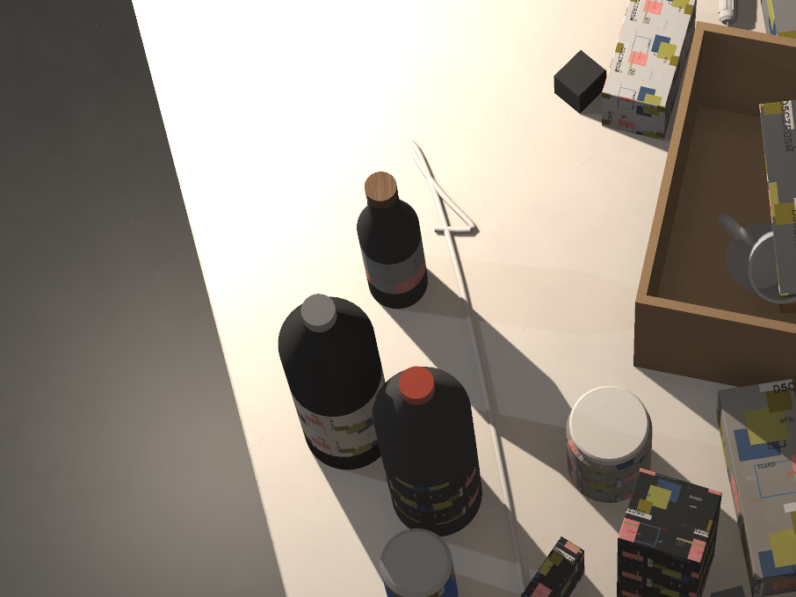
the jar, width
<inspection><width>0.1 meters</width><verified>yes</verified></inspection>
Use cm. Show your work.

True span ≈ 10.0 cm (as stated)
Answer: 10.0 cm
